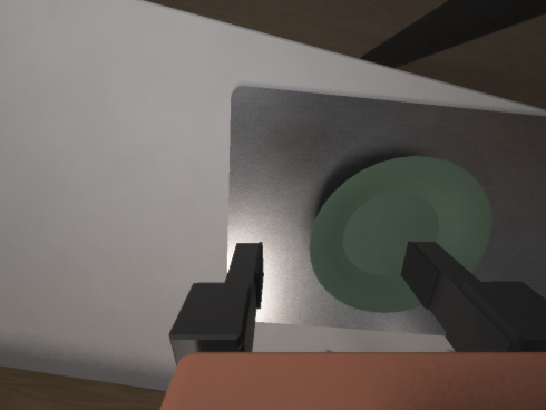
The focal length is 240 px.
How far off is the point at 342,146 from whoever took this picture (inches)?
9.5 inches.

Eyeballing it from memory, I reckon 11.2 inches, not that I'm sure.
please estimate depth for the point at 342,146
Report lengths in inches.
9.5 inches.

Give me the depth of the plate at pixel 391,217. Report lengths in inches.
10.4 inches.

